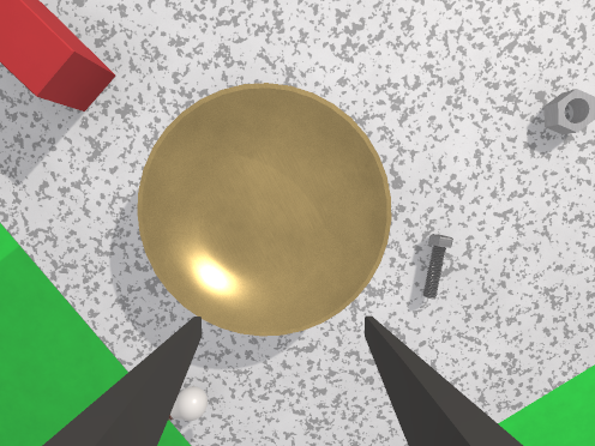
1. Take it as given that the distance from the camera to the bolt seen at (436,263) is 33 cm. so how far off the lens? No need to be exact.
33 cm
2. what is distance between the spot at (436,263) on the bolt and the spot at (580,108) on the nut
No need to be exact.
19 cm
